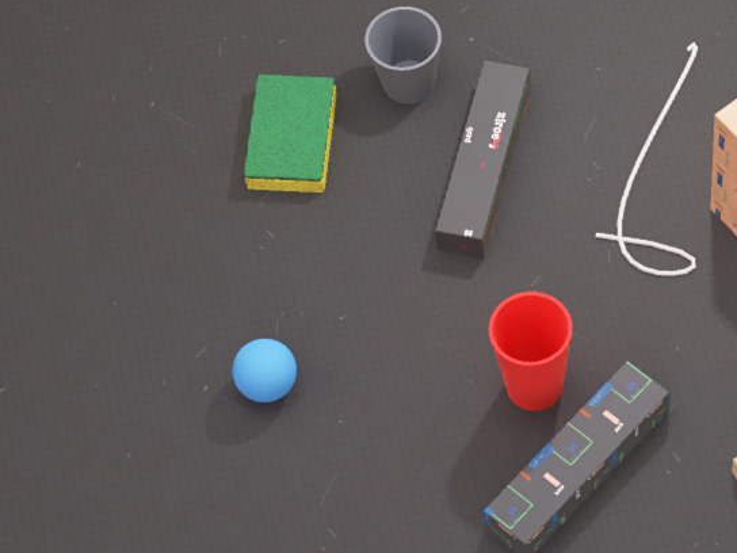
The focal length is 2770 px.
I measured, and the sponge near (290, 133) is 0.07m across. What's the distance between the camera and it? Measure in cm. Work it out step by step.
Real size = 7.0 cm (from the question)
Edge pixels: (251, 128), (330, 138)
Apparent size = sqrt((330 - 251)^2 + (138 - 128)^2) = 80 px
Distance from the camera = focal length * real size / apparent size = 2770 * 7.0 / 80 = 242.4 cm
